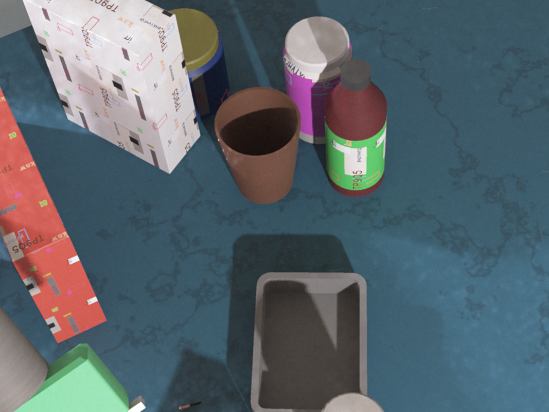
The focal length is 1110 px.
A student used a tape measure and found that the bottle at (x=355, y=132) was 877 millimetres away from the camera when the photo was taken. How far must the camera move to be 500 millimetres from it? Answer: 377 millimetres
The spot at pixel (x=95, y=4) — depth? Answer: Approximately 871 millimetres
